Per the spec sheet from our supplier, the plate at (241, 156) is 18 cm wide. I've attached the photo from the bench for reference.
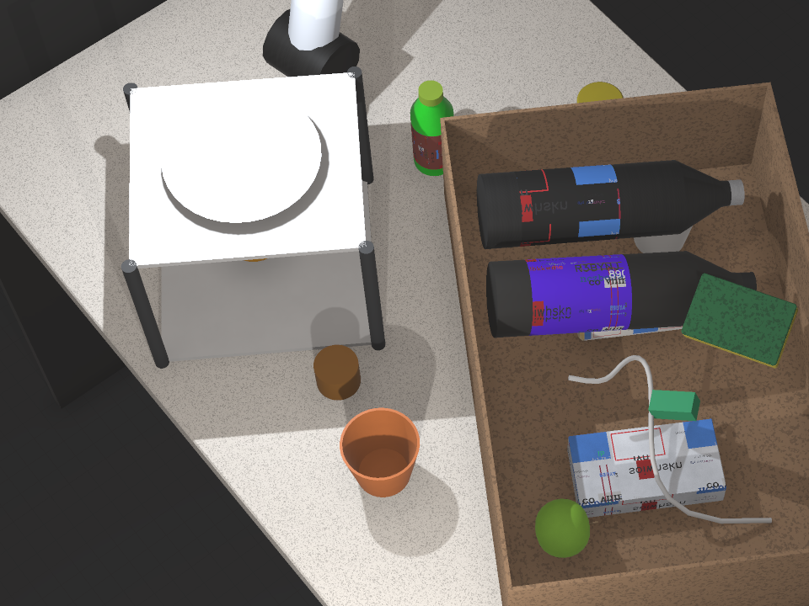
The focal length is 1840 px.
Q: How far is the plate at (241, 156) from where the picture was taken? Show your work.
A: Physical size ≈ 18.0 cm (given)
Edge pixels: (162, 156), (320, 156)
Apparent size = 320 − 162 = 158 px
Distance from the camera = focal length × physical size / apparent size = 1840 × 18.0 / 158 = 209.6 cm
